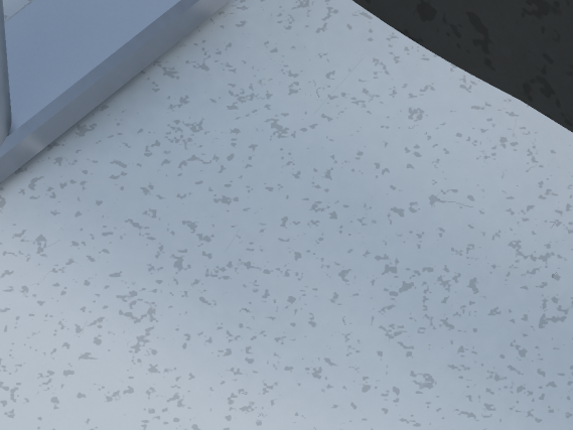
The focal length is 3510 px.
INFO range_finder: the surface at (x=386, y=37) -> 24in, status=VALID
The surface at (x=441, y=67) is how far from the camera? The camera is 23.8in from the surface at (x=441, y=67).
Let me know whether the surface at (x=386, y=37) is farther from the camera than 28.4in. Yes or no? No.
